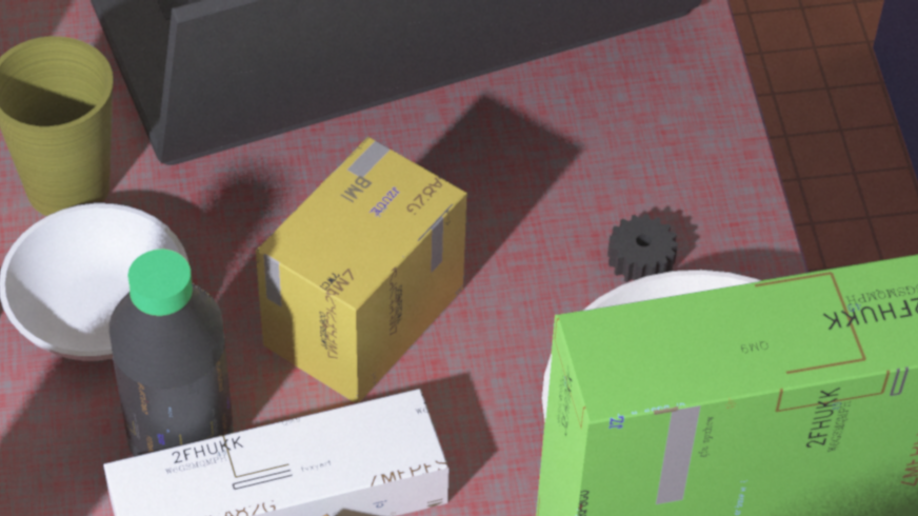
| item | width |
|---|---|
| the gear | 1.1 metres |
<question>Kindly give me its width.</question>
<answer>Roughly 0.04 metres. The 1.1 metres figure must have the wrong number or unit.</answer>
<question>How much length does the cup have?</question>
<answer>about 0.09 metres</answer>
